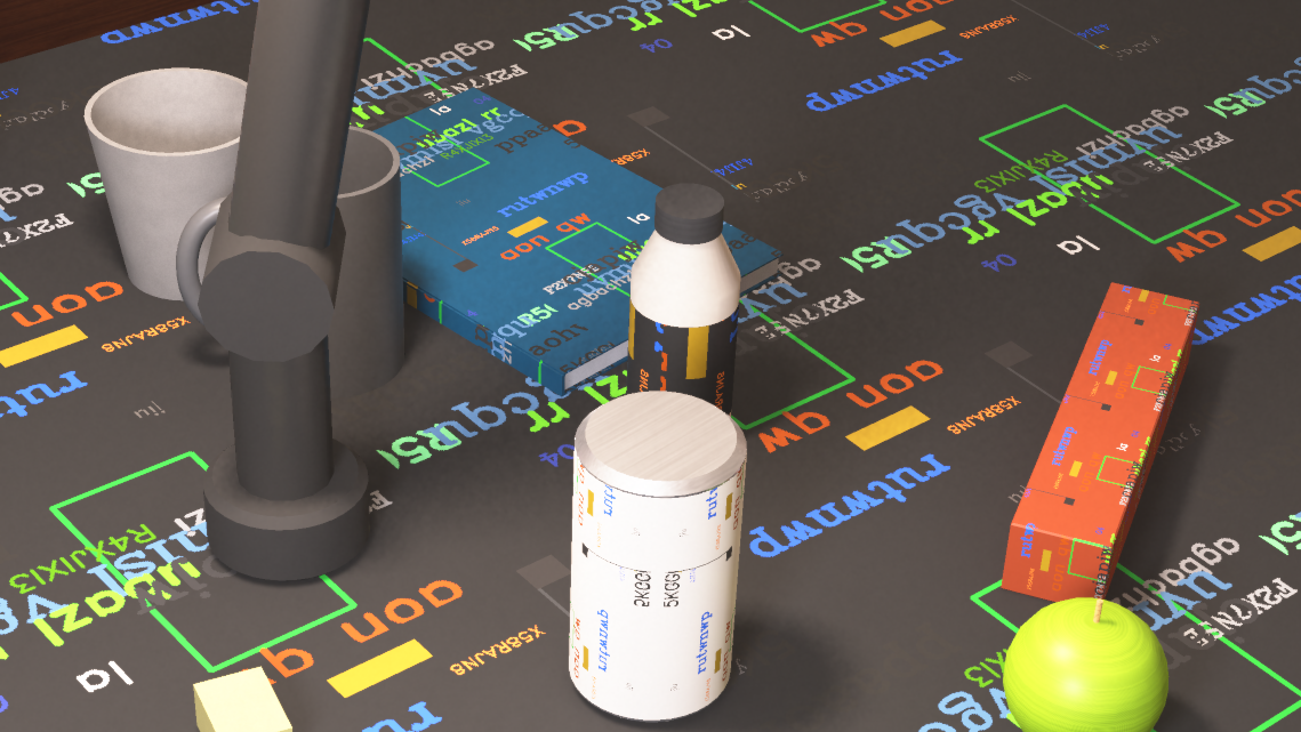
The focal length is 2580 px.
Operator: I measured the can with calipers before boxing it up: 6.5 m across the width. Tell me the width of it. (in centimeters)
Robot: That 6.5 m doesn't fit this picture. I'd estimate 6.5 cm.
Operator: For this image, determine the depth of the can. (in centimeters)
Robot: 97.7 cm
